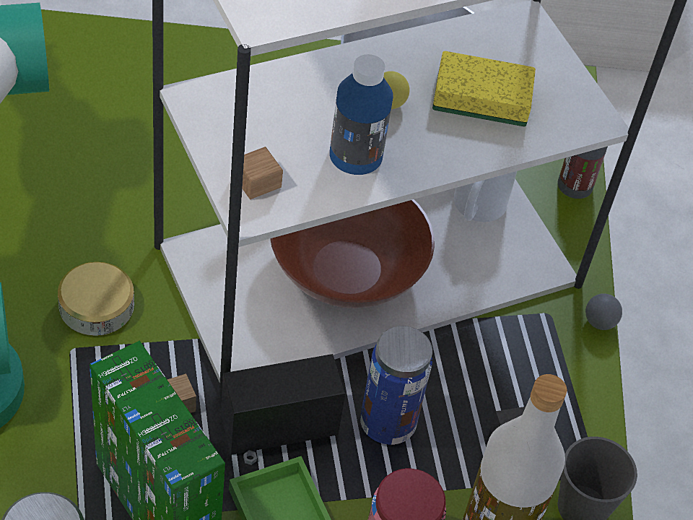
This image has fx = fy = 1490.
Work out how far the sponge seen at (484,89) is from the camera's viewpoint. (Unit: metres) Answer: 1.57m
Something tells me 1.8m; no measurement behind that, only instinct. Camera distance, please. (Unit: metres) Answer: 1.57m
